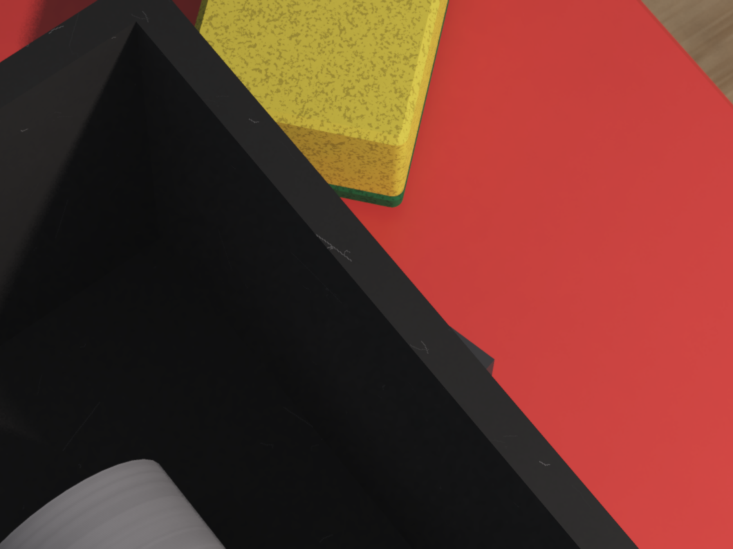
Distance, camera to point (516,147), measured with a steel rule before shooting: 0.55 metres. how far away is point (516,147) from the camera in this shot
That's given as 0.55 metres.
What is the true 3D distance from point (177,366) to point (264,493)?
0.031 metres
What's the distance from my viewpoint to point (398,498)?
The camera is 0.498 metres from point (398,498).
